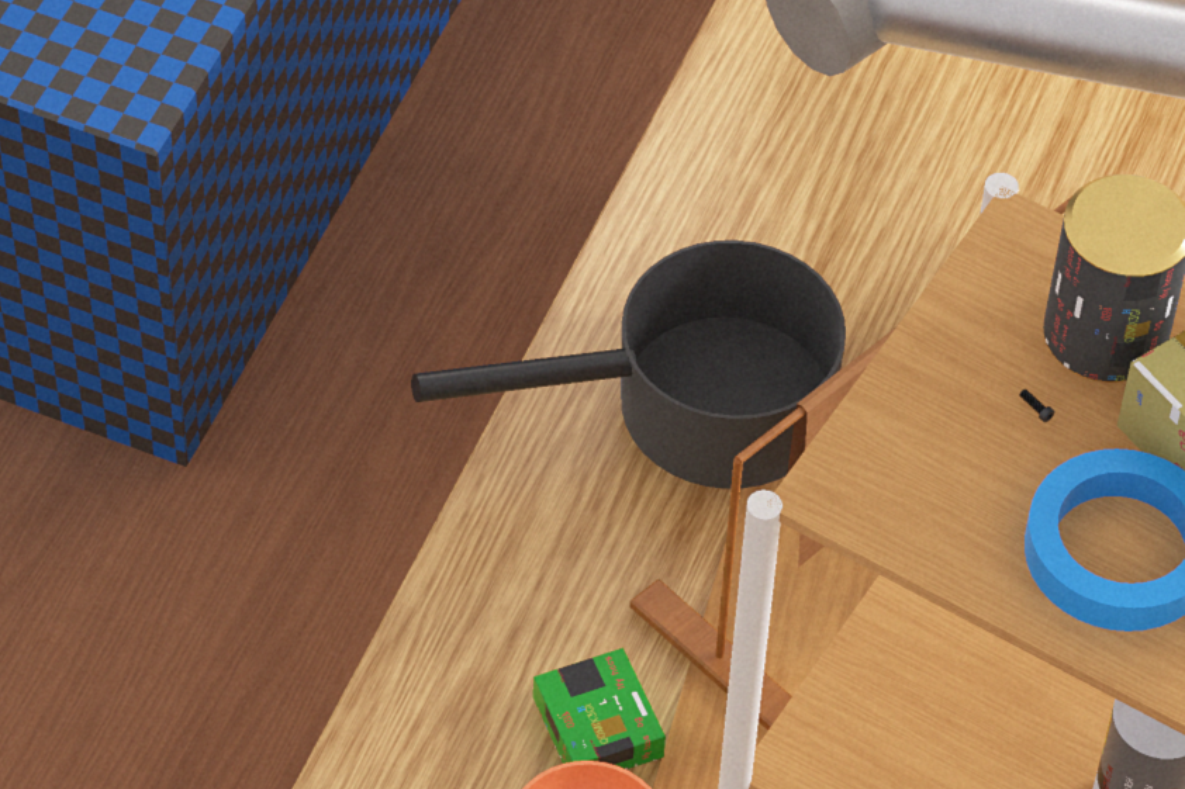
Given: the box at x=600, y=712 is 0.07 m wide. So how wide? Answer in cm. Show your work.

Real size = 7.0 cm (as stated)
No estimate is needed, so the answer is 7.0 cm.
